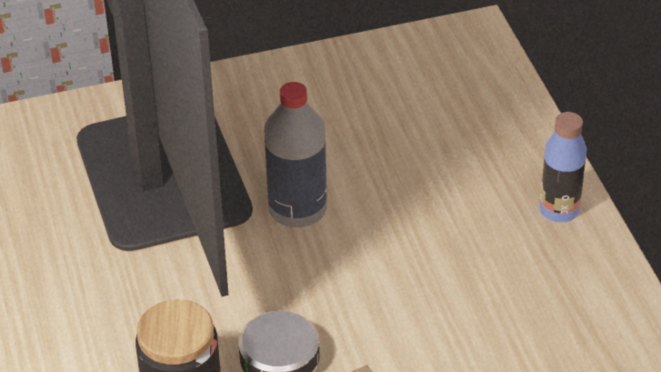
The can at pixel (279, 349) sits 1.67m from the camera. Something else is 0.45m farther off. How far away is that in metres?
2.12m.
